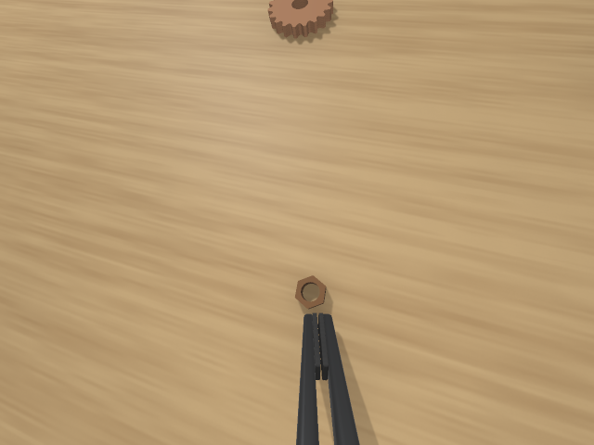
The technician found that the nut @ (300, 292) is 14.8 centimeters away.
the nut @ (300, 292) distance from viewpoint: 14.8 centimeters.
